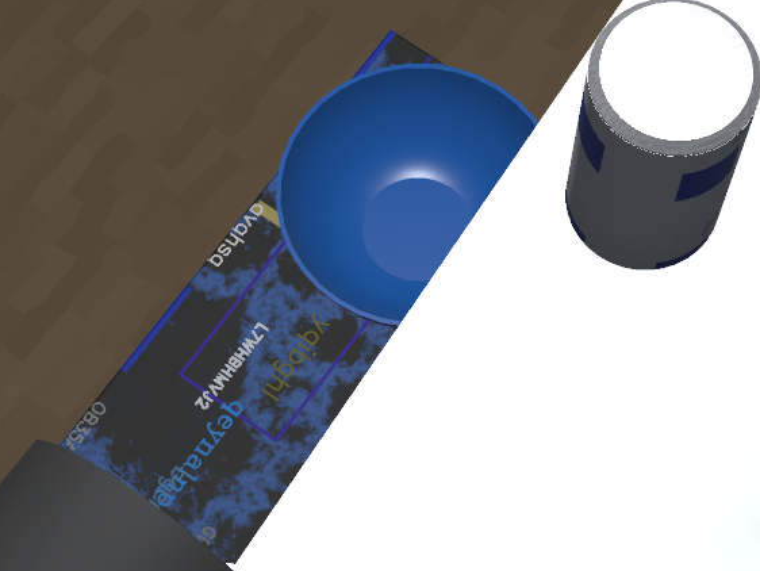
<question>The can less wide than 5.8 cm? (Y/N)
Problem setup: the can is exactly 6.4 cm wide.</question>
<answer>N</answer>
